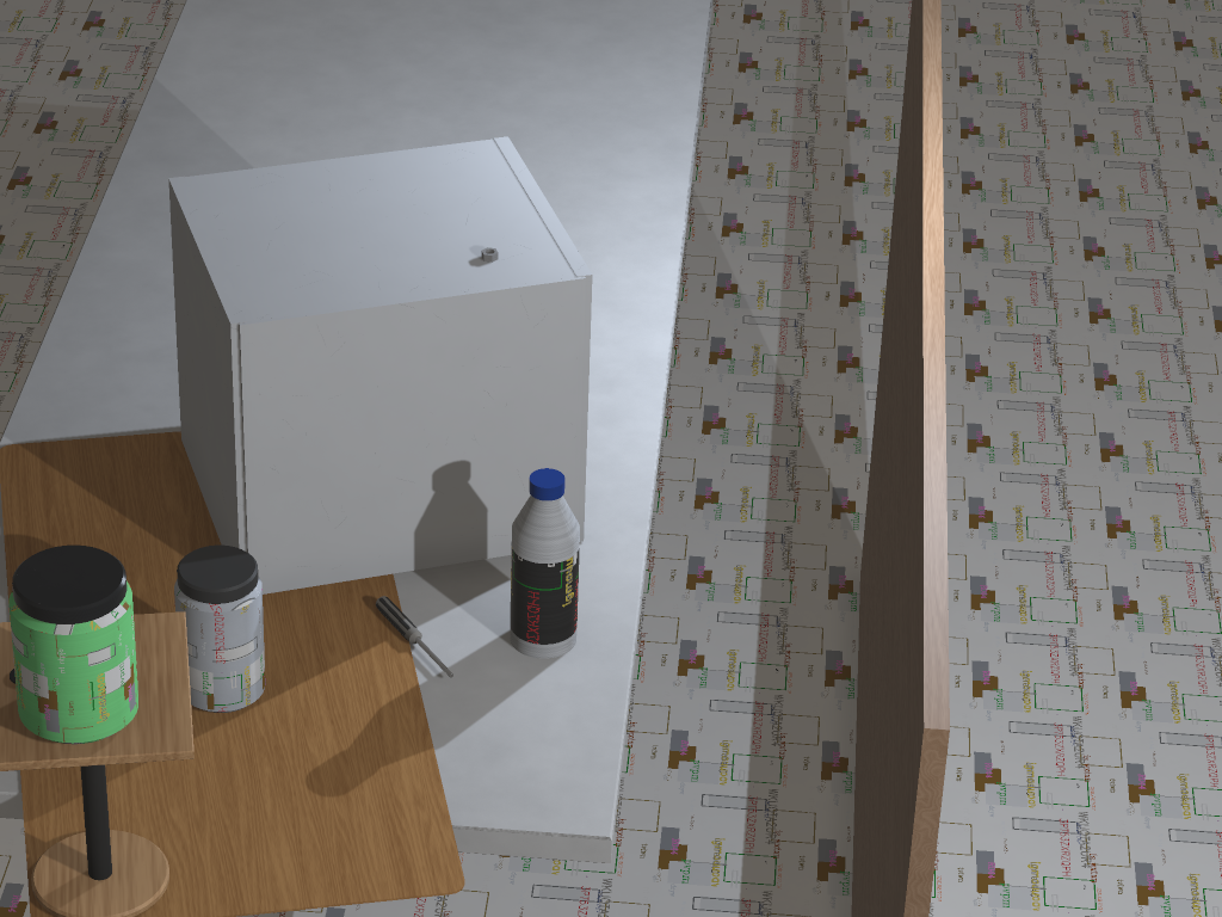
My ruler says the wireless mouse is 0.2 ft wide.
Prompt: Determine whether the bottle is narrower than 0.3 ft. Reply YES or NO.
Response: YES.

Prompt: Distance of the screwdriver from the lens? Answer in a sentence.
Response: The camera is separated from the screwdriver by 9.4 ft.

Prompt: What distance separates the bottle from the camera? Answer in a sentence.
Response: The bottle sits 9.2 ft from the camera.

